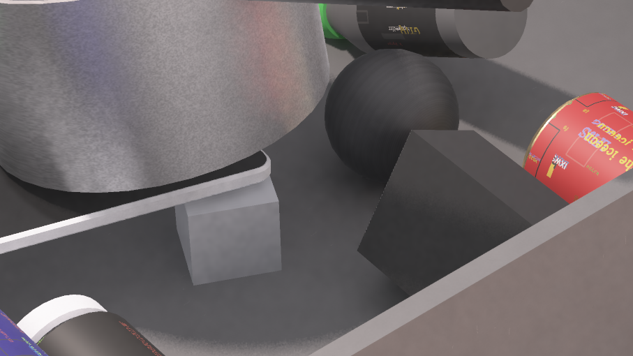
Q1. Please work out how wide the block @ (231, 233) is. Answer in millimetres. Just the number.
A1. 48

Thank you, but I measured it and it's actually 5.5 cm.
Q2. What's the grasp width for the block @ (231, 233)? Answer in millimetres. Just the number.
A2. 55

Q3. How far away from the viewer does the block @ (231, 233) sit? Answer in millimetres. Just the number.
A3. 1116

